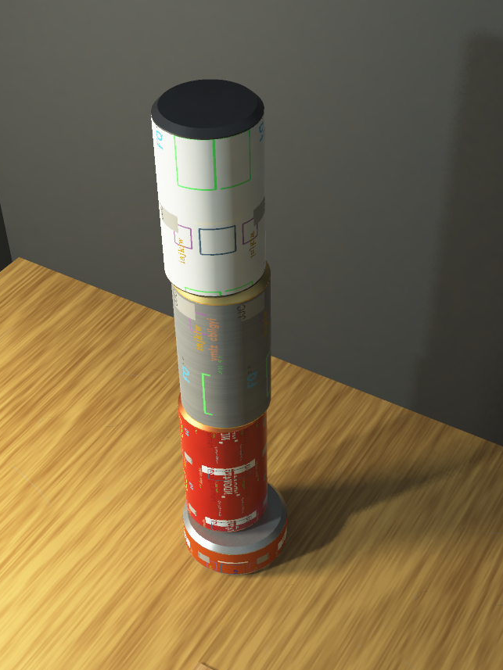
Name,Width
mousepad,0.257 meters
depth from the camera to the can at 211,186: 0.61 meters
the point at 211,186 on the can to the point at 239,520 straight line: 0.314 meters
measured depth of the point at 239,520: 0.822 meters
